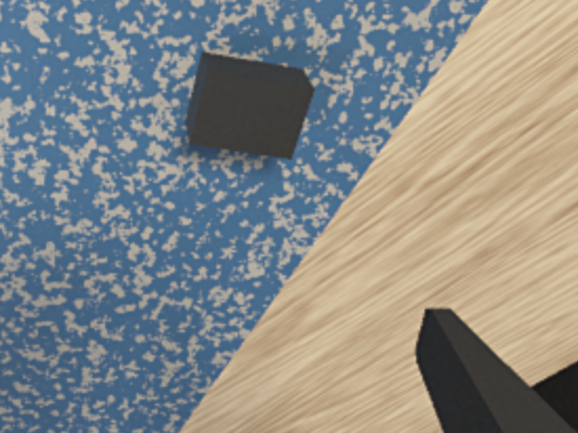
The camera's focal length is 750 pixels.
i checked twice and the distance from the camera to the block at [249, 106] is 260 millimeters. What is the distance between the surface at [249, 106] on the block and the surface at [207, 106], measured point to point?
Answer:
14 millimeters.
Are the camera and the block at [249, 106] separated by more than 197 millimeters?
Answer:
Yes.
